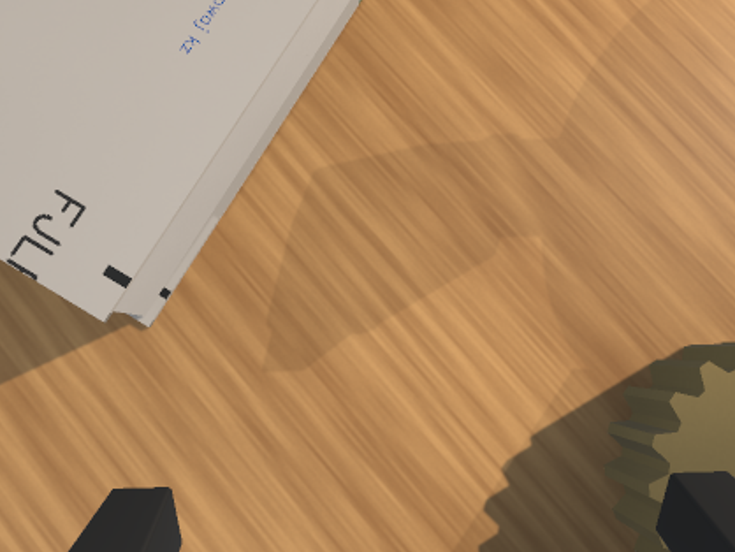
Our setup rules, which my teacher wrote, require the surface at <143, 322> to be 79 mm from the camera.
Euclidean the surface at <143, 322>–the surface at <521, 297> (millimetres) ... 83
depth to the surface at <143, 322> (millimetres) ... 109
